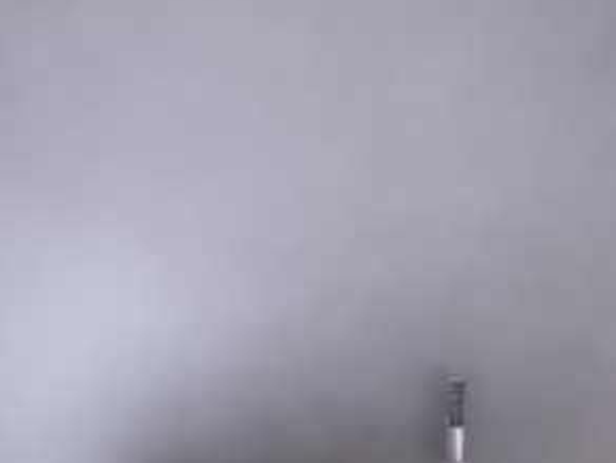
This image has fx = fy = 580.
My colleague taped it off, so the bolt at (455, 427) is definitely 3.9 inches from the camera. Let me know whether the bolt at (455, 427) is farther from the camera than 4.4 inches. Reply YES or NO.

NO

